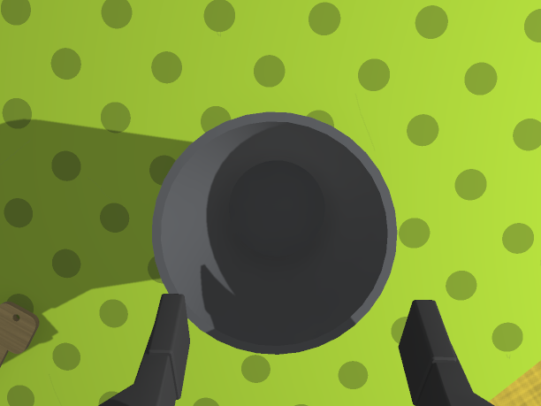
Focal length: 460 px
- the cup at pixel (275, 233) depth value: 0.241 metres
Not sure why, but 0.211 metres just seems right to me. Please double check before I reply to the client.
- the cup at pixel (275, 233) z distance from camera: 0.241 metres
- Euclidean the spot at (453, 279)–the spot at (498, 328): 0.035 metres
